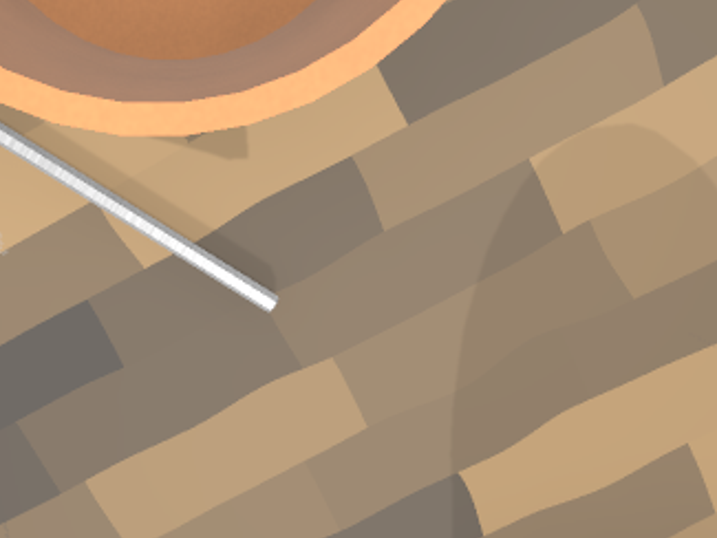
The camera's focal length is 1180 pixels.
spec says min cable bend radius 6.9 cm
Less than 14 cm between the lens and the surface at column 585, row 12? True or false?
false
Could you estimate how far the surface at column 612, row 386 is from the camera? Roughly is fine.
about 21 cm
